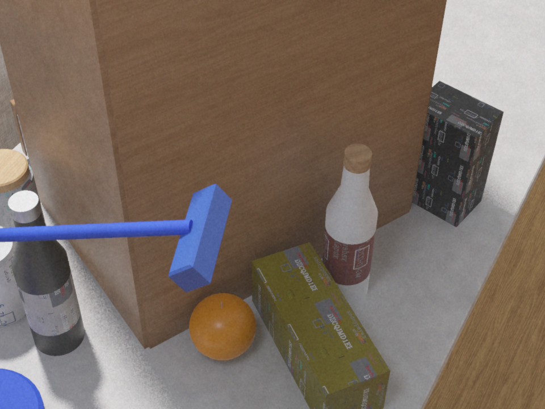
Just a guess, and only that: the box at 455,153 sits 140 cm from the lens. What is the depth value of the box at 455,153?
roughly 114.3 cm

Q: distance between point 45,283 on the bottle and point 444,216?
roughly 54 cm

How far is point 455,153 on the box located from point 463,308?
roughly 19.5 cm

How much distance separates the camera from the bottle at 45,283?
roughly 97.9 cm

